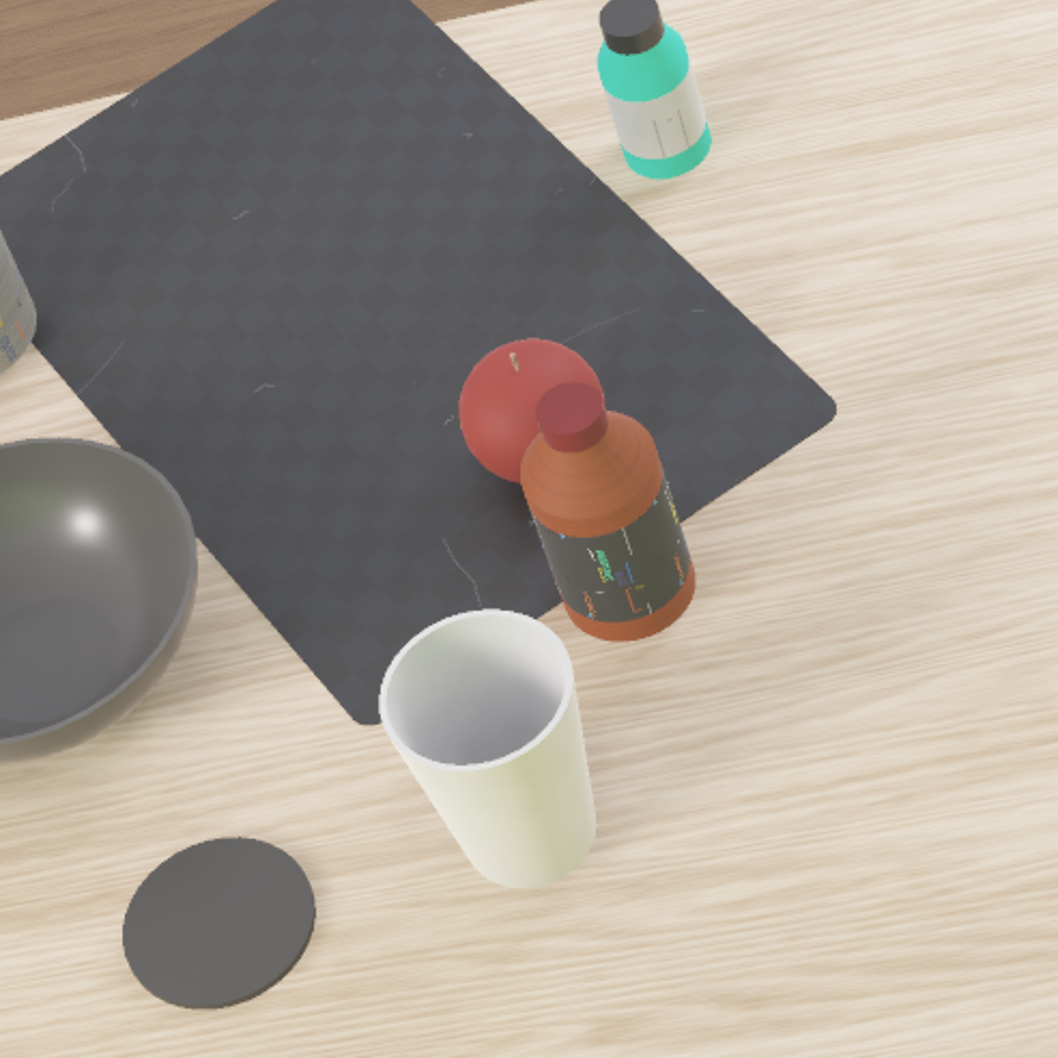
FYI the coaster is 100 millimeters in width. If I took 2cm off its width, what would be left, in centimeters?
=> It works out to 8cm.
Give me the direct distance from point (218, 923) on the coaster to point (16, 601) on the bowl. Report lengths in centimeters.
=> In the real scene, point (218, 923) on the coaster and point (16, 601) on the bowl are separated by 26cm, point to point.
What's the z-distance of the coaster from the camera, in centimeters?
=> Relative to the camera, the coaster sits at a depth of 231cm.
